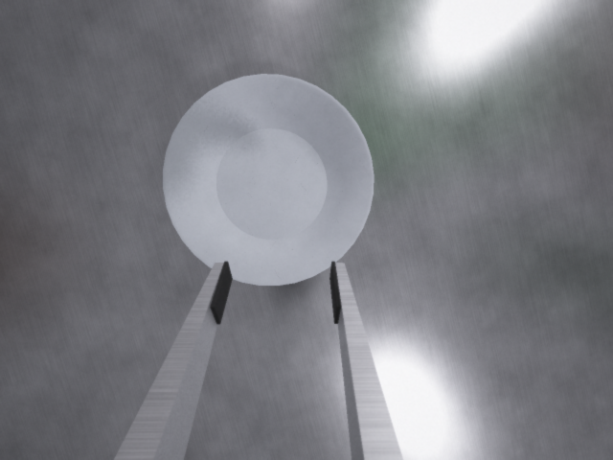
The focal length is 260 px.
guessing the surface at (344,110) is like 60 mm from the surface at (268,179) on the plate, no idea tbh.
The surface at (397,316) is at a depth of 281 mm.
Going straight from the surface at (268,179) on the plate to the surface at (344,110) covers 99 mm.
